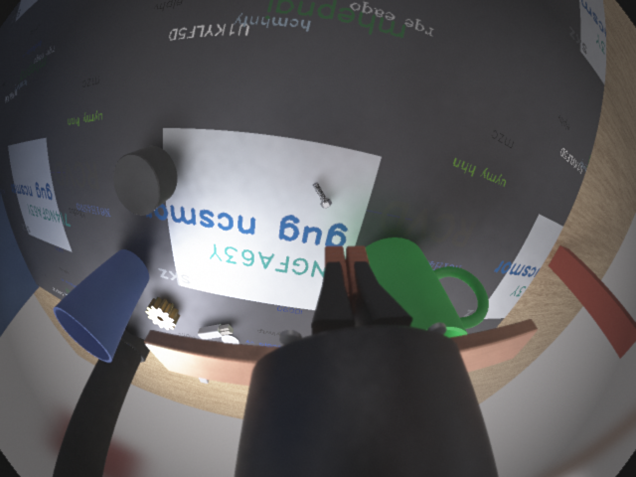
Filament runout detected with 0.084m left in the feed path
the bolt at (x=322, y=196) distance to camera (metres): 0.182
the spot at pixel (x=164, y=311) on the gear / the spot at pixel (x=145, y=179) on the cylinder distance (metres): 0.181
